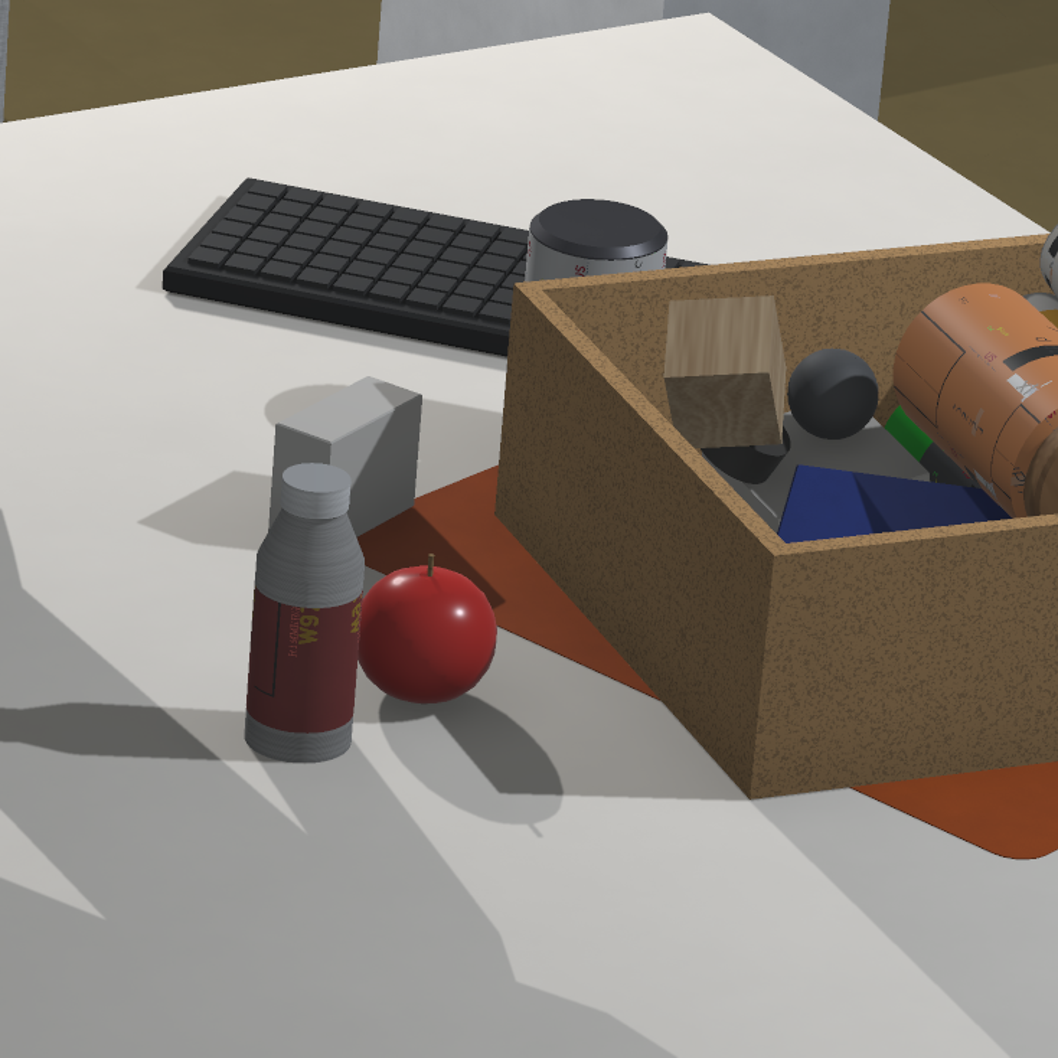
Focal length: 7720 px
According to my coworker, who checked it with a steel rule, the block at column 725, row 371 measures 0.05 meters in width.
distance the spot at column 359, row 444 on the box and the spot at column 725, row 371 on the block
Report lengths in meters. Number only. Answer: 0.17
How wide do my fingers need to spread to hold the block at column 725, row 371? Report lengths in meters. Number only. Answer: 0.05
